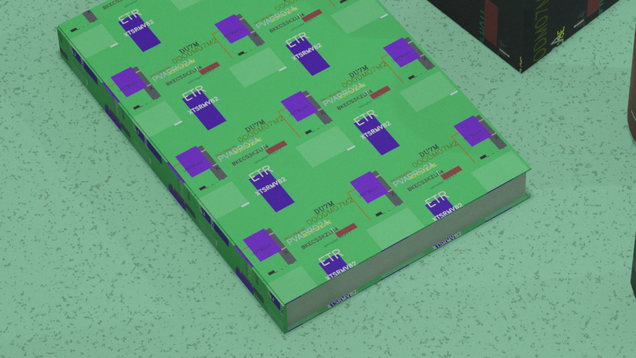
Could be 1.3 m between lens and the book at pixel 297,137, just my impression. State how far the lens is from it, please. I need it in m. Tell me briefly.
Estimated at 1.4 m.
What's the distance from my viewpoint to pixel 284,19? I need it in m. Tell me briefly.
The camera is 1.4 m from pixel 284,19.
